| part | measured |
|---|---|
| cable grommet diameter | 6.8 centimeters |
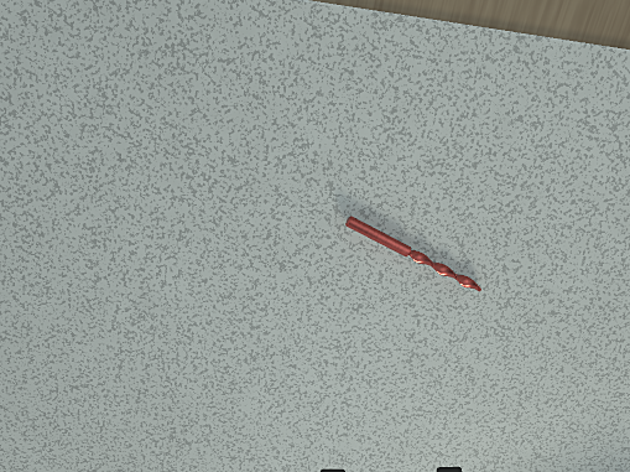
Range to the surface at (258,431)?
Approximately 20.6 centimeters
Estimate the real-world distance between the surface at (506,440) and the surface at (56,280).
Approximately 17.9 centimeters
